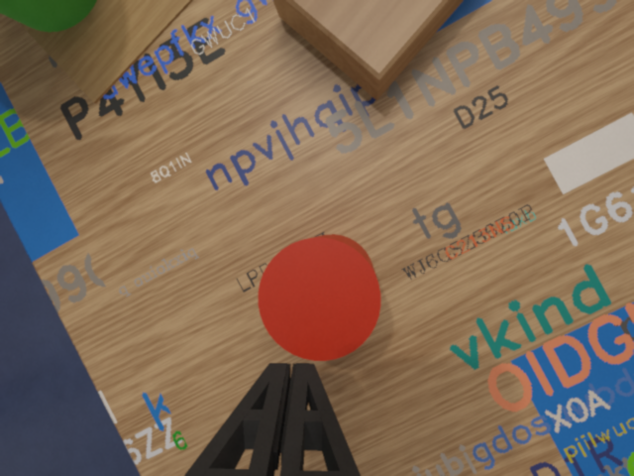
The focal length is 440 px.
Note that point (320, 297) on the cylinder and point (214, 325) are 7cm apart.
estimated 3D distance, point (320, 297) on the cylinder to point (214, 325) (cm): 7
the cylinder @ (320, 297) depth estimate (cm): 11
